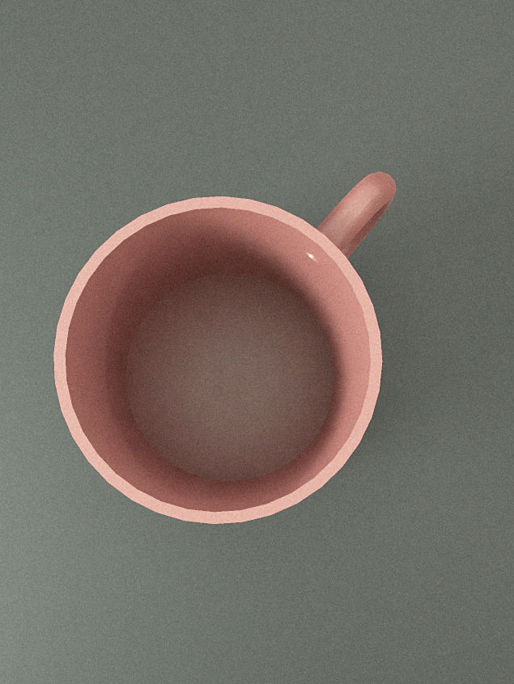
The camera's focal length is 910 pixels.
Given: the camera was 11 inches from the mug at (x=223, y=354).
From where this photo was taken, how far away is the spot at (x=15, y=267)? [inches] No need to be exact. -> Around 11 inches
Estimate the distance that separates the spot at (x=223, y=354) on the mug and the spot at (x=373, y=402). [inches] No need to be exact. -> Around 4 inches
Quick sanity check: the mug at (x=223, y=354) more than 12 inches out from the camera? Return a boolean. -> False
